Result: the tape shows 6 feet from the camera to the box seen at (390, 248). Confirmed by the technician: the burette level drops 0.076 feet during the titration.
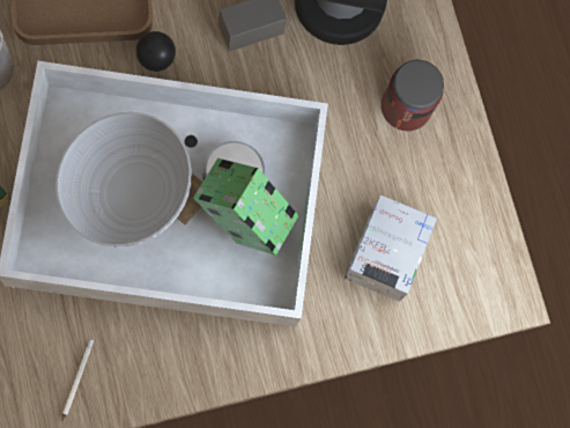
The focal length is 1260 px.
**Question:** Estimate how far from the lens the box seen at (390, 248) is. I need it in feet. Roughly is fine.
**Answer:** 6 feet

